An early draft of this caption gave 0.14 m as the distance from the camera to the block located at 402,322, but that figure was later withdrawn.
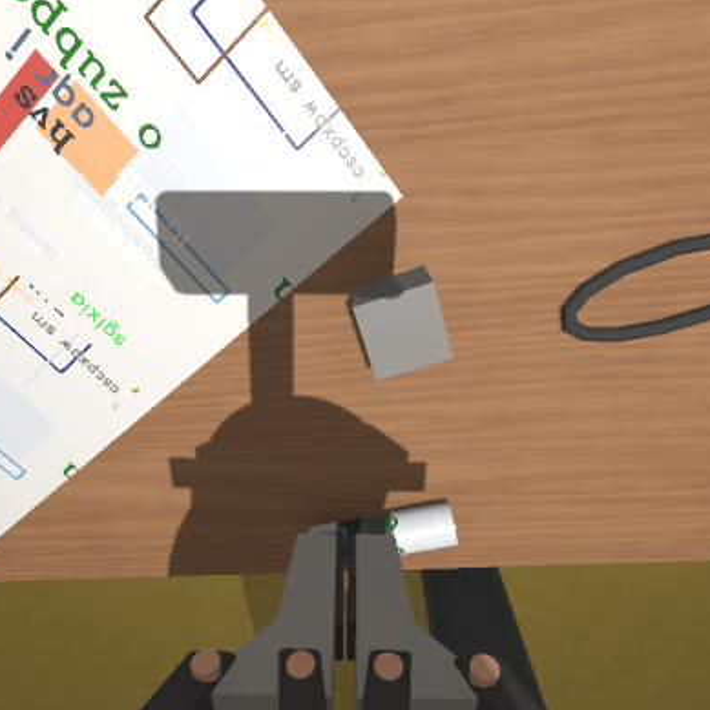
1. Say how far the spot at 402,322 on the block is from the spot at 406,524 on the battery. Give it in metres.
0.104 m
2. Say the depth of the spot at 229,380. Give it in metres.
0.235 m
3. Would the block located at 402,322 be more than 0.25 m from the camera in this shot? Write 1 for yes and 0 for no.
0
